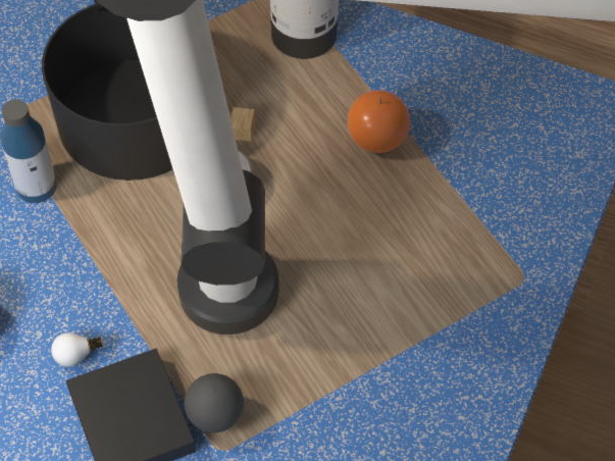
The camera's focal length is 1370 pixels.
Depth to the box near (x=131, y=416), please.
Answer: 4.9 ft
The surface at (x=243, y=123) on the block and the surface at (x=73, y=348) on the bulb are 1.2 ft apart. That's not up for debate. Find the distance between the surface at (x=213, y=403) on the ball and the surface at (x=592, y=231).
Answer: 1.7 ft
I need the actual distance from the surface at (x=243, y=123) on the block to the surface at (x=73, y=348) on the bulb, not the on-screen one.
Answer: 1.2 ft
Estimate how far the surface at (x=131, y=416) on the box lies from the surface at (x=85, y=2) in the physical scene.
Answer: 2.1 ft
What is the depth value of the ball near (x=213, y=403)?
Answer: 4.7 ft
